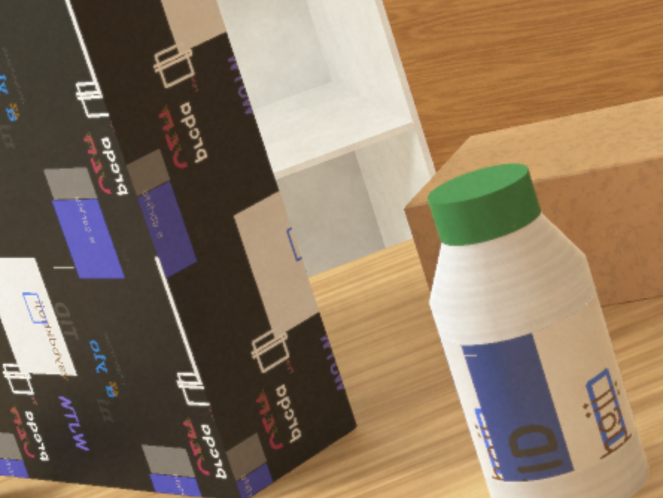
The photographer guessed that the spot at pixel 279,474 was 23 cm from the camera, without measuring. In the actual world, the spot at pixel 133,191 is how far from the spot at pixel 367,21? 150.6 cm
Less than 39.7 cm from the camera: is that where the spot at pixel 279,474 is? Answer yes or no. no
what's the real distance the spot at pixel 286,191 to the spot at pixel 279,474 173.1 cm
